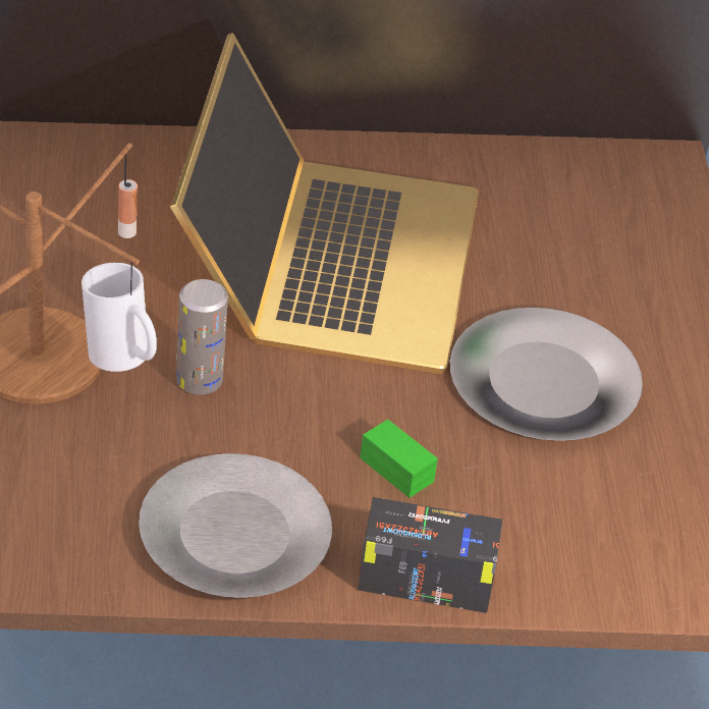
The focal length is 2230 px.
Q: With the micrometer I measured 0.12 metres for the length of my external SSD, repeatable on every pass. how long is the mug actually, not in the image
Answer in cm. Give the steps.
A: Depth ≈ 240.8 cm
Endpoints: (114, 263), (124, 370)
Apparent size = √((124 - 114)² + (370 - 263)²) = 107 px
True size = depth · apparent size / focal length = 240.8 · 107 / 2230 = 11.6 cm
